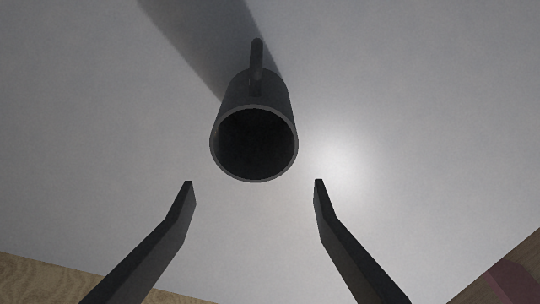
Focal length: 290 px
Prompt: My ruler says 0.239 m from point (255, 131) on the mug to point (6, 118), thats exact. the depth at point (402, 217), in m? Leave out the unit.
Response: 0.346

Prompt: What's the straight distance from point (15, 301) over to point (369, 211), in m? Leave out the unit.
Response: 0.423

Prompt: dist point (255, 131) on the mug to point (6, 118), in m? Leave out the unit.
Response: 0.239

